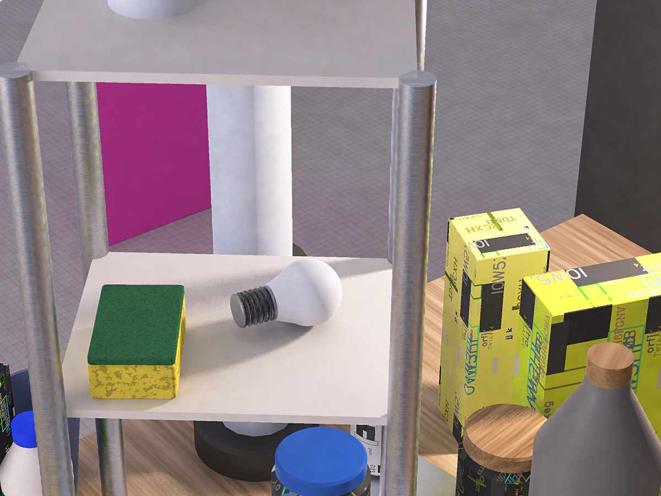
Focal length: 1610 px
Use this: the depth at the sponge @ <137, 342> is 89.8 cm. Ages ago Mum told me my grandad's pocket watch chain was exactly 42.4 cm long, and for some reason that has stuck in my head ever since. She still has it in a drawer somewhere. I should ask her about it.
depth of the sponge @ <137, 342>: 89.8 cm
